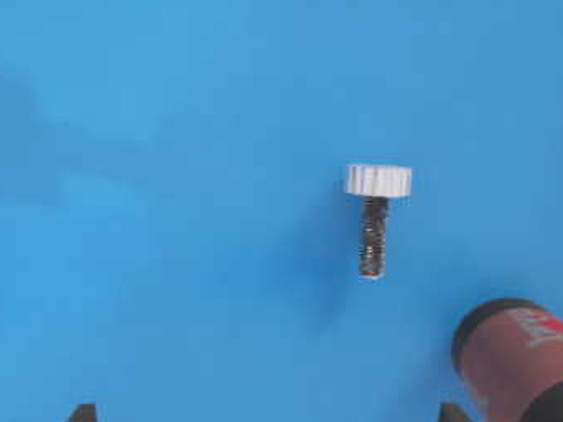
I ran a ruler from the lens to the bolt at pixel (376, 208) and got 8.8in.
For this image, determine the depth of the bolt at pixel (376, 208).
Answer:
8.8in.
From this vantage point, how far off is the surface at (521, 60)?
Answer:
Roughly 9.1in.
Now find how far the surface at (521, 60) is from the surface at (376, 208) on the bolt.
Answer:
Roughly 3in.
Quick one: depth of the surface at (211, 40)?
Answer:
Roughly 9.2in.
